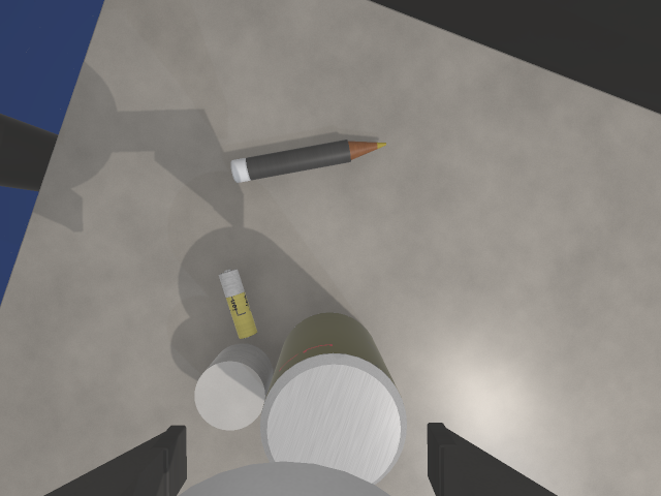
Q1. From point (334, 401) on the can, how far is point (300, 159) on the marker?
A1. 165 mm

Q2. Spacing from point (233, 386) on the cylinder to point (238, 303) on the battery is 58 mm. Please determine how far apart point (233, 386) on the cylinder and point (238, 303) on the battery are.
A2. 58 mm

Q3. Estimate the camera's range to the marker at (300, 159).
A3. 282 mm

